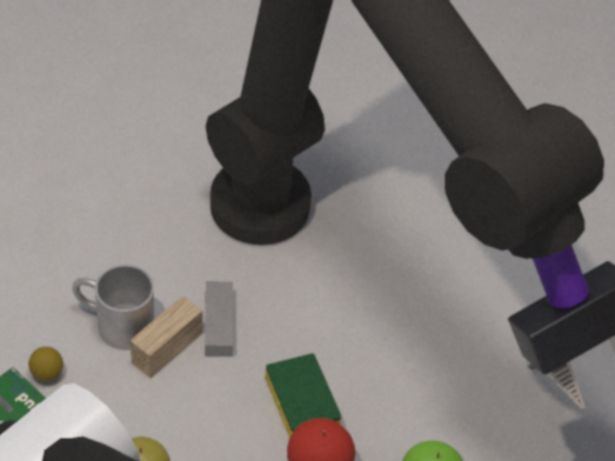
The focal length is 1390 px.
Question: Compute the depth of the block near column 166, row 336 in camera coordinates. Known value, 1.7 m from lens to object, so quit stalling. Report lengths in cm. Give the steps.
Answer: Distance from the camera: about 170.0 cm (as stated)
Answer: 170.0 cm
